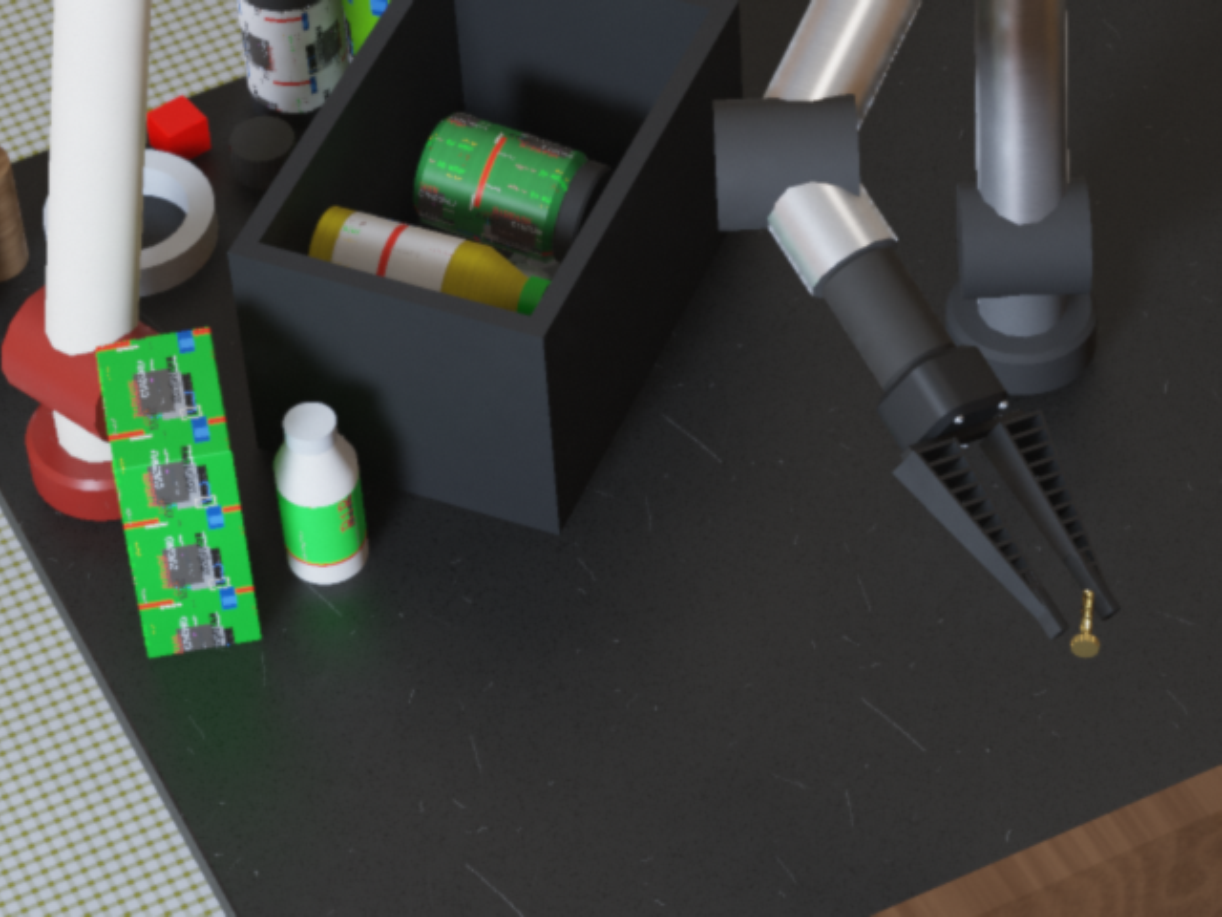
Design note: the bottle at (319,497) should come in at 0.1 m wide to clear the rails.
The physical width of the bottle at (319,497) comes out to 0.05 m.
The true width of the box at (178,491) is 0.07 m.
